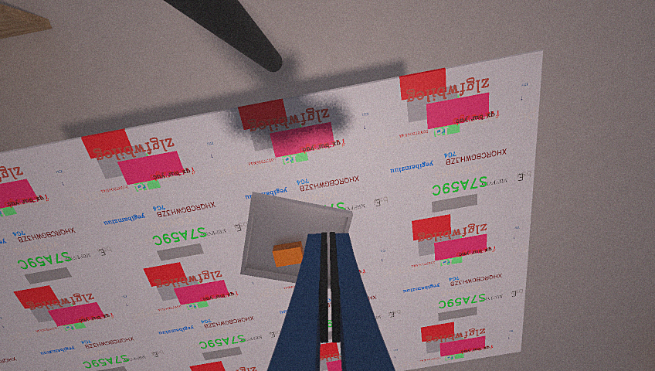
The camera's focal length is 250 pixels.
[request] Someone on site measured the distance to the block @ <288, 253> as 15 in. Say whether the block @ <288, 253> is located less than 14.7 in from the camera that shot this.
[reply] Nope.
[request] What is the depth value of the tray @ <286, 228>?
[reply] 15.3 in.
